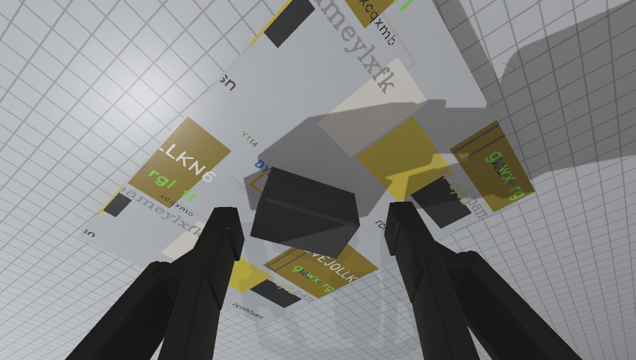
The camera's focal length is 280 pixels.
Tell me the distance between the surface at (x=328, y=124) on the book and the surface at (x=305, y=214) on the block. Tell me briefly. About 42 mm apart.
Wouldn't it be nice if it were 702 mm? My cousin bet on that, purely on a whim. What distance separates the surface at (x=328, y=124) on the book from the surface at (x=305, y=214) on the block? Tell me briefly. Approximately 42 mm.
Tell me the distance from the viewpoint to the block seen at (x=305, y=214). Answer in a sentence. The depth is 124 mm.
